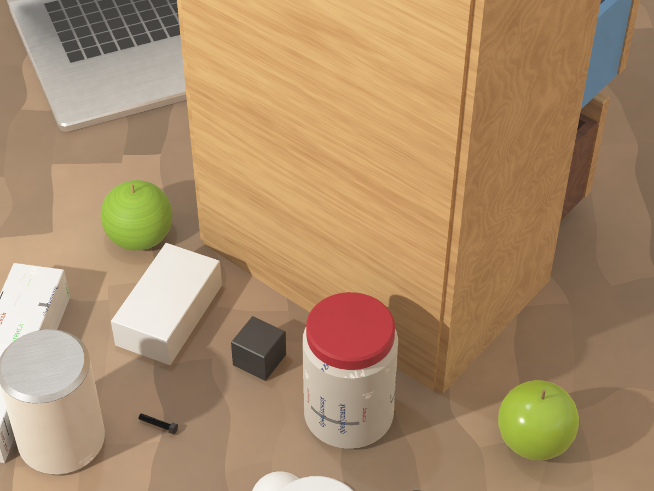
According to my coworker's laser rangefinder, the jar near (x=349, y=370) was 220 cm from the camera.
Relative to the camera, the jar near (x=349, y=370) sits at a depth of 220 cm.
